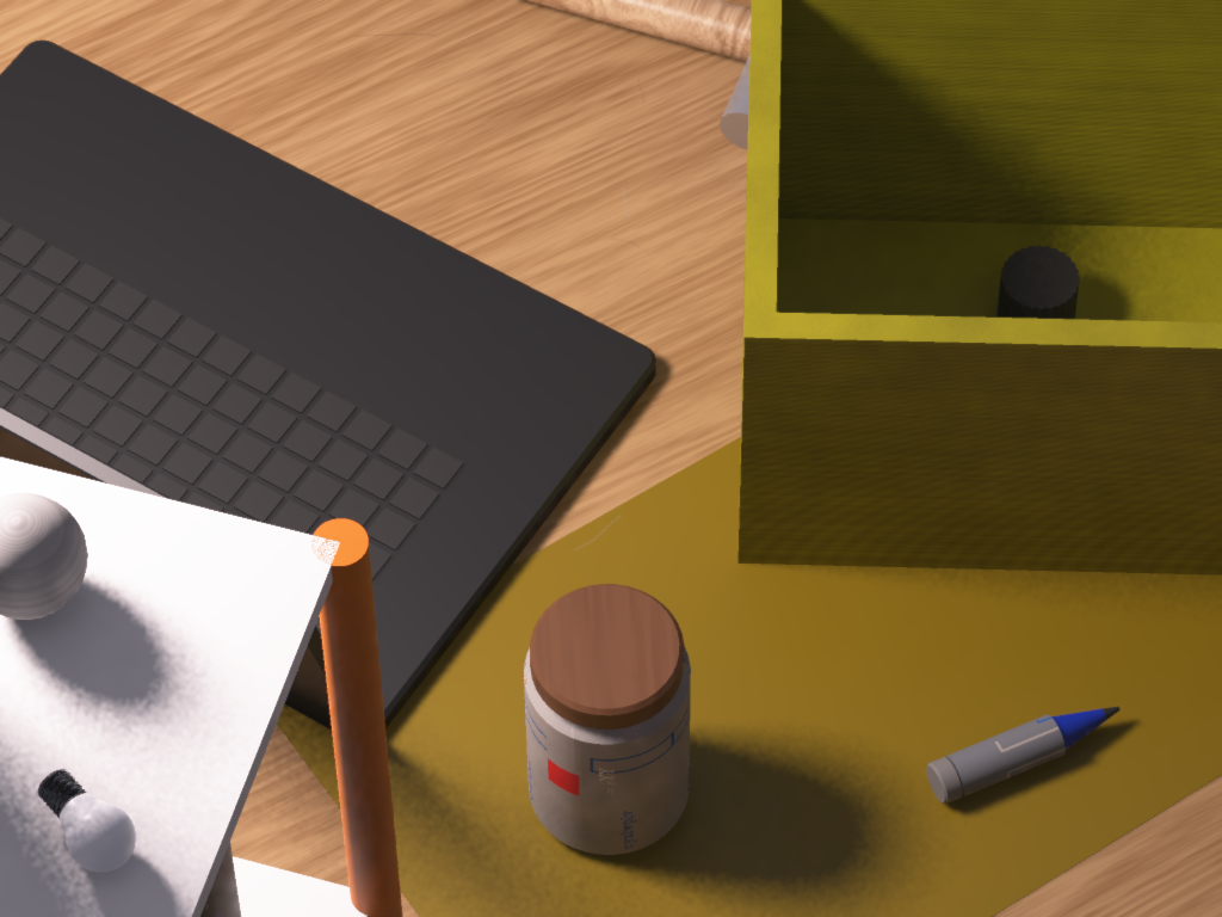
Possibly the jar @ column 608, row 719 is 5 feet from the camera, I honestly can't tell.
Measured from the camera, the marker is 7 feet away.
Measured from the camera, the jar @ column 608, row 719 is 6 feet away.
